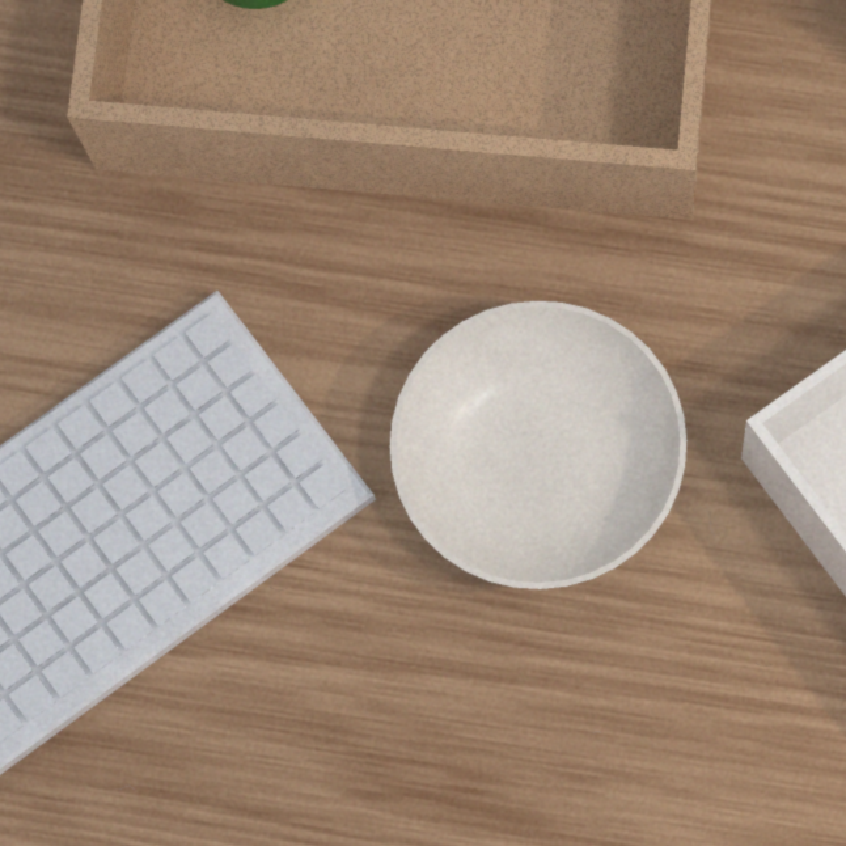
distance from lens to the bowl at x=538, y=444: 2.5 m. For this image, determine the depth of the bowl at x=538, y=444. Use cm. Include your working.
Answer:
Distance from the camera = 250.0 cm (your figure)
Answer: 250.0 cm
